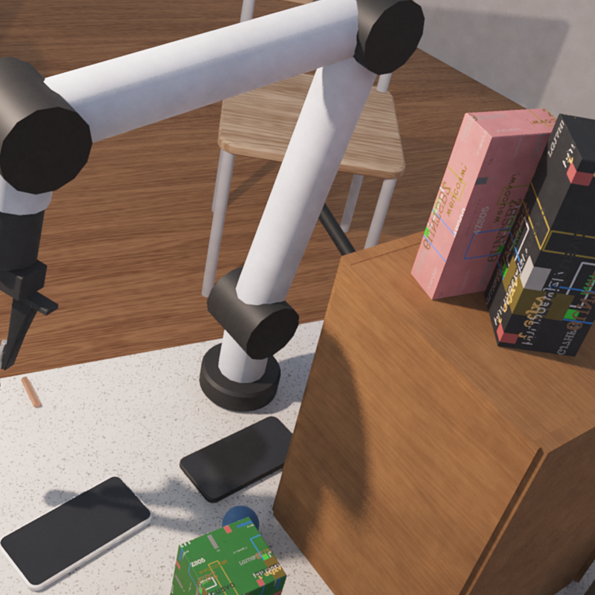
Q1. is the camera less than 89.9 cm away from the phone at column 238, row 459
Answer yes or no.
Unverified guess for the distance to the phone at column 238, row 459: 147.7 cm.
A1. No.

